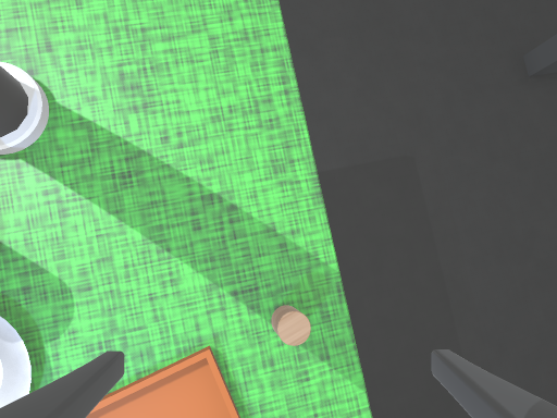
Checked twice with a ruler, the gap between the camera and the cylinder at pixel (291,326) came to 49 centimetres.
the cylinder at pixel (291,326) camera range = 49 centimetres
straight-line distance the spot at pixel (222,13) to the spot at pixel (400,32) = 117.1 centimetres
